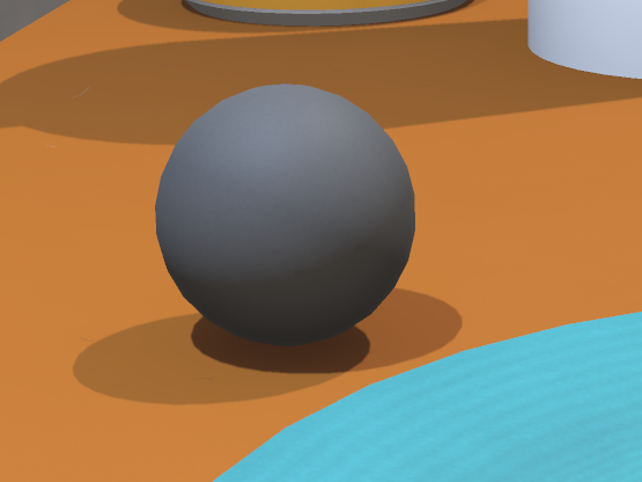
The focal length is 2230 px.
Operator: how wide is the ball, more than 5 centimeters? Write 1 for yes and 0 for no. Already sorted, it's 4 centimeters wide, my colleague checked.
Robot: 0
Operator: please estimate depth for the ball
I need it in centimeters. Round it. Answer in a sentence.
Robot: The depth is 33 centimeters.
